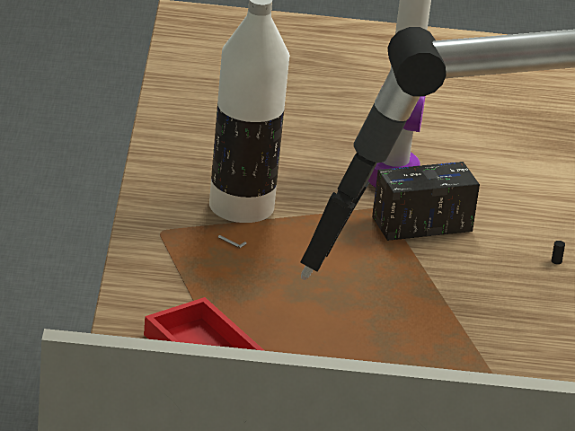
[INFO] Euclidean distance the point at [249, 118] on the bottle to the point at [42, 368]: 0.77 meters
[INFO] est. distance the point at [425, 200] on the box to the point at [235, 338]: 0.38 meters
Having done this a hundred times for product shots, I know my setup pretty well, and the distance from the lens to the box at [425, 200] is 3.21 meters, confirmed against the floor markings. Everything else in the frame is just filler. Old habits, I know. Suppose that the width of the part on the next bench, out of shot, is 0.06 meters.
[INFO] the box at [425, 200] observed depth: 3.21 meters
